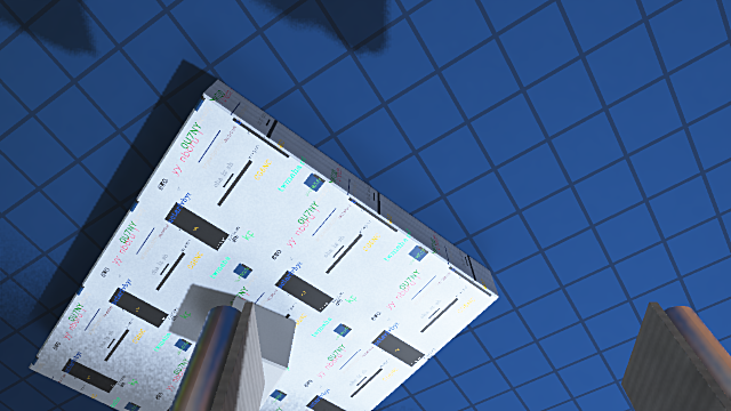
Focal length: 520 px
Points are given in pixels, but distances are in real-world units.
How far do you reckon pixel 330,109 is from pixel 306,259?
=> It's about 2.5 inches.
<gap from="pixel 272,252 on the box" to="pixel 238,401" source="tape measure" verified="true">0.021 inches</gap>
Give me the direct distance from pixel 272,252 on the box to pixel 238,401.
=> Roughly 5 inches. The 0.021 inches figure must have the wrong number or unit.
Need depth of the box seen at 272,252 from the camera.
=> 8.4 inches from the camera.
